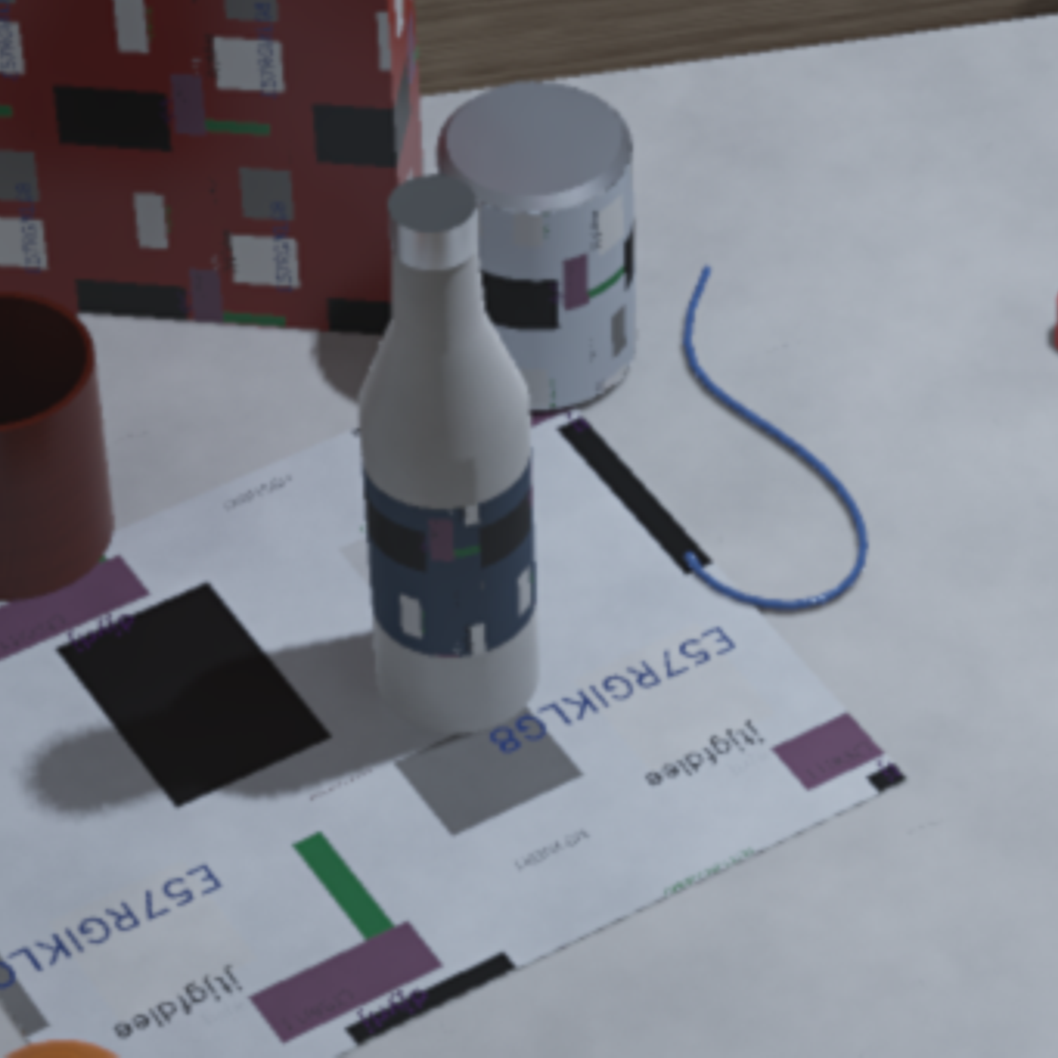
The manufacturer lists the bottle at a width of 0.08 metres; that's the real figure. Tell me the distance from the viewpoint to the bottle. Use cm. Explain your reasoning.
True span ≈ 8.0 cm (from the question)
Edges: (360, 457), (527, 449)
Span in pixels = √((527 - 360)² + (457 - 449)²) = 167 px
Focal length ≈ 5570 px
Depth = focal length × true span / span in pixels = 5570 × 8.0 / 167 = 266.8 cm
